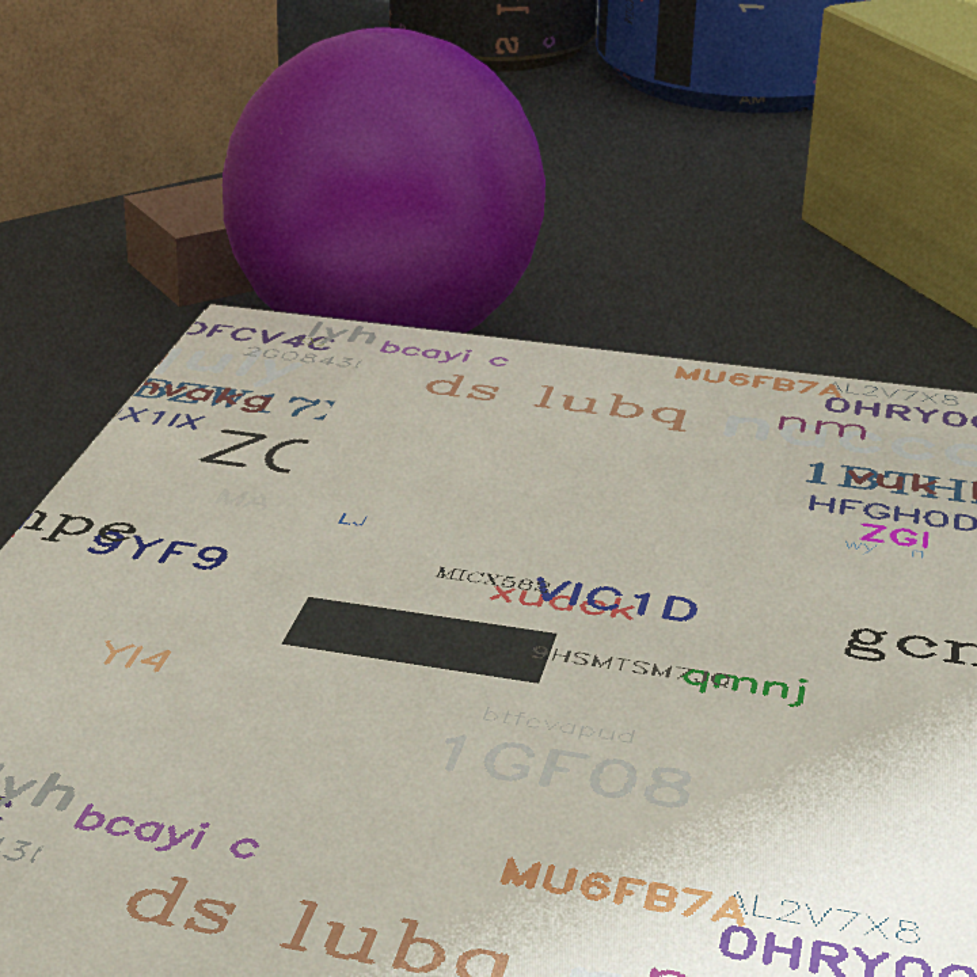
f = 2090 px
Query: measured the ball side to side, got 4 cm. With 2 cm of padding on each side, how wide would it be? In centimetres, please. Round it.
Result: 8 cm
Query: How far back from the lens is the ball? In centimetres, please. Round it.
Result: 25 cm
